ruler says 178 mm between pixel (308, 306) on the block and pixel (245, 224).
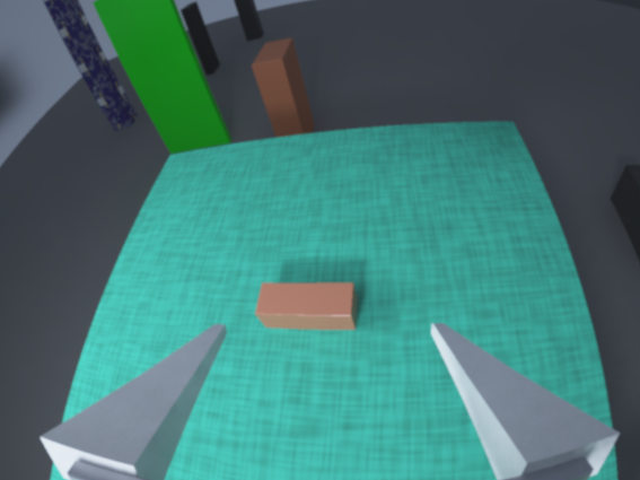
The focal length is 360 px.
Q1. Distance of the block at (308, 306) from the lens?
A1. 329 mm

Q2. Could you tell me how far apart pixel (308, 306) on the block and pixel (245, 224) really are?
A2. 178 mm

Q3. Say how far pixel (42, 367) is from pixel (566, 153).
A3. 2484 mm

